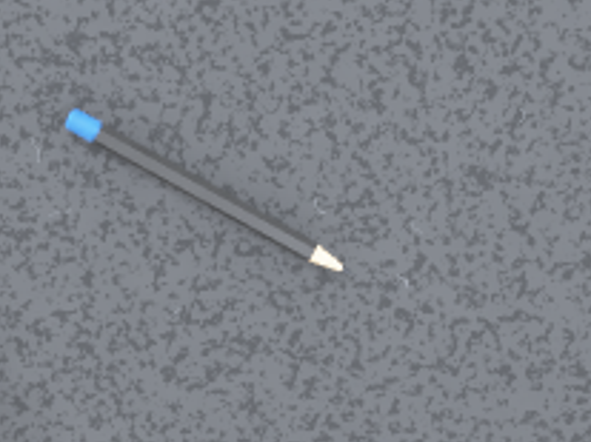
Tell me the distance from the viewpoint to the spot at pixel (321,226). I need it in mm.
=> around 379 millimeters
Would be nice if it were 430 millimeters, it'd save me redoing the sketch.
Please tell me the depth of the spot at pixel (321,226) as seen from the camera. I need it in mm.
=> around 379 millimeters
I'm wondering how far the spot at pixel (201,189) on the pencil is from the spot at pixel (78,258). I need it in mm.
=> around 57 millimeters
